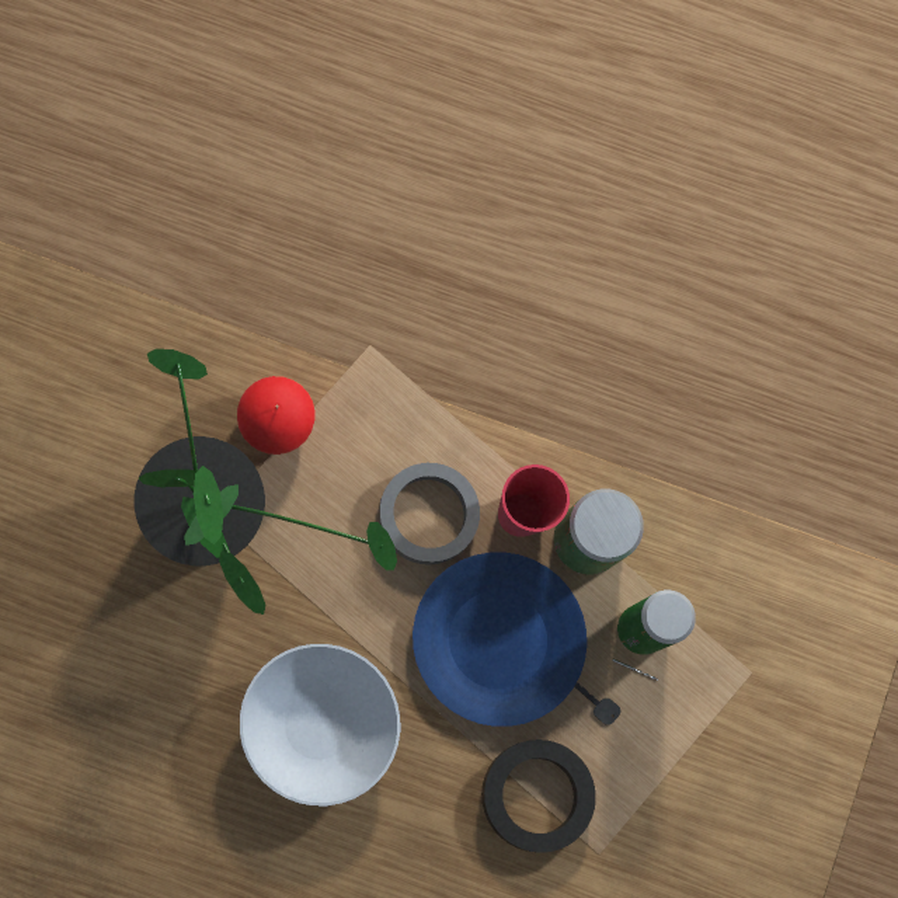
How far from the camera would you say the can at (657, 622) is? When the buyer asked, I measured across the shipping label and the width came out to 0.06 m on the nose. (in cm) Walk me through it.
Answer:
Actual size ≈ 5.0 cm
Edges: (646, 598), (666, 646)
Size in the image = sqrt((666 - 646)^2 + (646 - 598)^2) = 52 px
Focal length ≈ 2060 px
Distance = focal length * actual size / size in the image = 2060 * 5.0 / 52 = 198.1 cm
